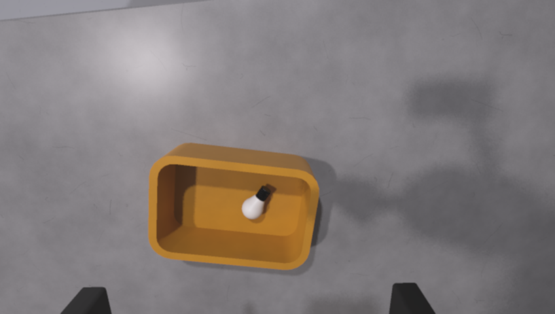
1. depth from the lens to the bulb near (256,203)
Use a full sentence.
Along the camera's viewing axis, the bulb near (256,203) is 292 mm out.
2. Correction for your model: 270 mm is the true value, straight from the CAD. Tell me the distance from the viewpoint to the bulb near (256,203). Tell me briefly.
The bulb near (256,203) is at a depth of 270 mm.
